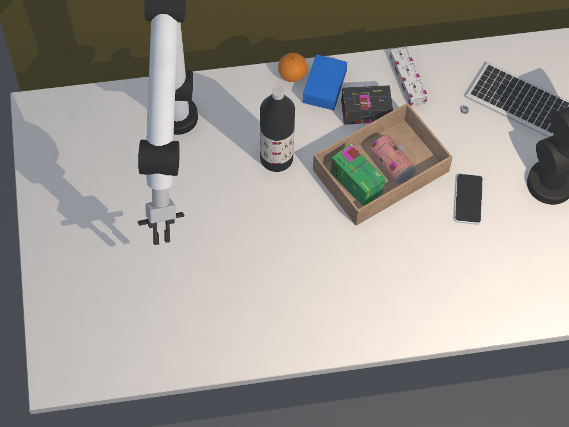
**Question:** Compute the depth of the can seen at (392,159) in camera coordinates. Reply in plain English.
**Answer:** I'd say 3.31 m.

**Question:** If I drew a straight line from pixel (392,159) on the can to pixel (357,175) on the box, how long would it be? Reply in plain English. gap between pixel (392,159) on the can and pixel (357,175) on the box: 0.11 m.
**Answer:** The answer is 0.11 m.

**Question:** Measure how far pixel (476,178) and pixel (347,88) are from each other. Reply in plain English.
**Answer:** I get 0.42 m.

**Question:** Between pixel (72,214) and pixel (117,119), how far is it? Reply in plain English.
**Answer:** It comes to 0.3 m.

